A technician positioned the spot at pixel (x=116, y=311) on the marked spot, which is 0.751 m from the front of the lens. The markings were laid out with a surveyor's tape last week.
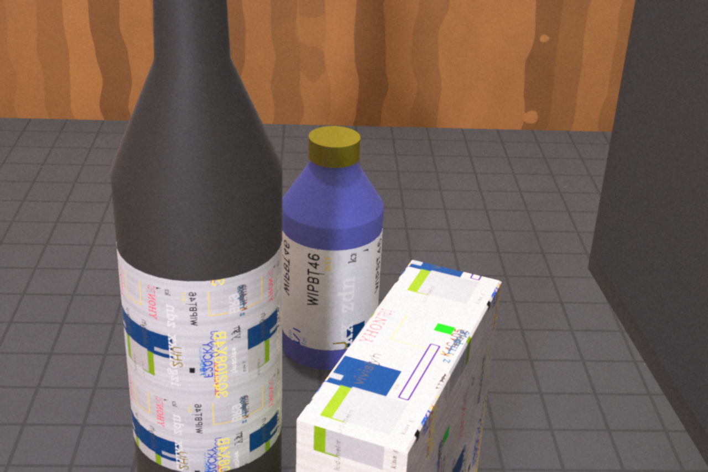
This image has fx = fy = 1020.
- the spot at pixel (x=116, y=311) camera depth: 0.751 m
